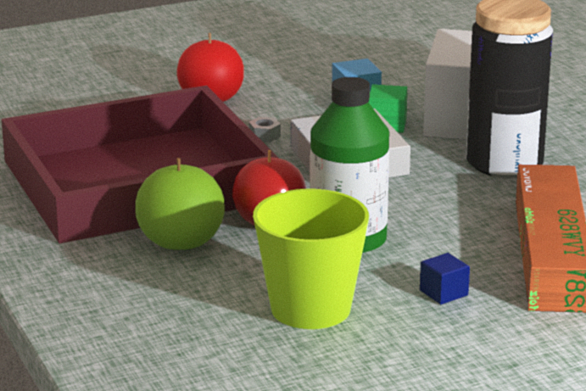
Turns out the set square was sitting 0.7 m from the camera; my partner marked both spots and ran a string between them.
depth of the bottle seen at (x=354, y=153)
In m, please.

About 1.34 m

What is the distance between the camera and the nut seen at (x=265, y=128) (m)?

About 1.57 m

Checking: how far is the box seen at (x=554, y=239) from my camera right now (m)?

About 1.32 m

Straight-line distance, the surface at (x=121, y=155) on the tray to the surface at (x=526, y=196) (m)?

About 0.38 m

